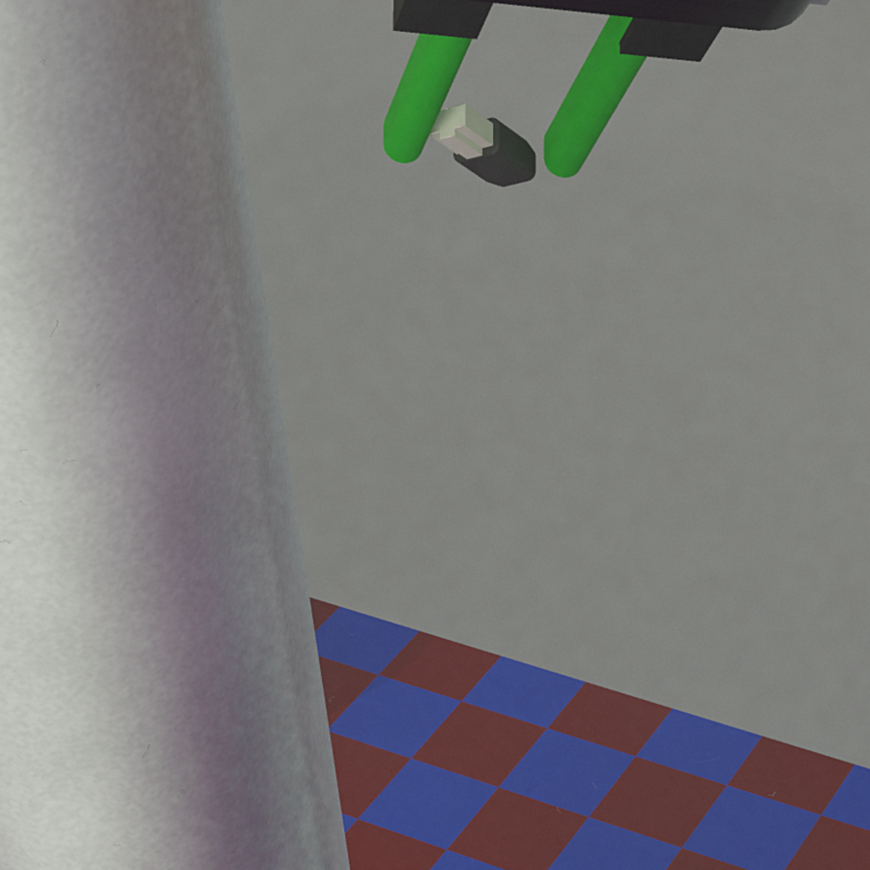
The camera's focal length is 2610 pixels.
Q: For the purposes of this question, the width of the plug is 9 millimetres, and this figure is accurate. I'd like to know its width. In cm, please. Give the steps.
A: Actual size ≈ 0.9 cm (from the question)
No estimate is needed, so the answer is 0.9 cm.
